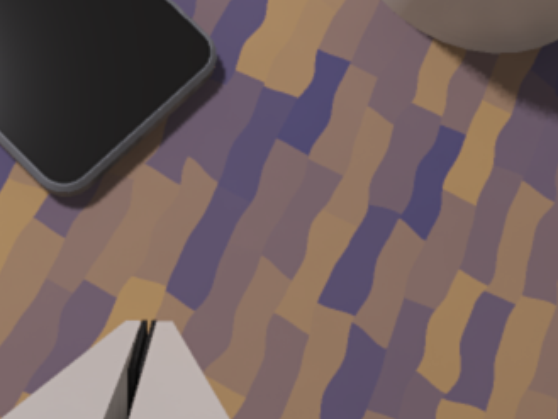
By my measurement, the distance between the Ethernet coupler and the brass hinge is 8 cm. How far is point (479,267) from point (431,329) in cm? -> 2.6 cm
